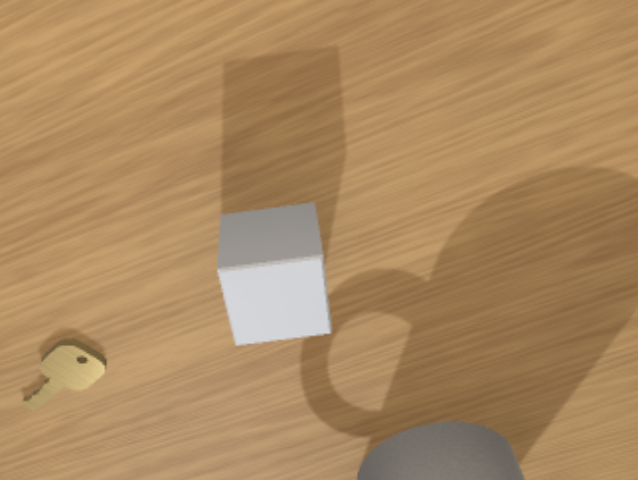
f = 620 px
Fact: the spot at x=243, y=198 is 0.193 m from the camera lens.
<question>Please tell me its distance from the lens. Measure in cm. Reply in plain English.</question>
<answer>The camera is 19.3 cm from the spot at x=243, y=198.</answer>
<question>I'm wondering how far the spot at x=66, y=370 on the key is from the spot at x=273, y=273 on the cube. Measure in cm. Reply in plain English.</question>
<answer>Straight line: 10.2 cm.</answer>
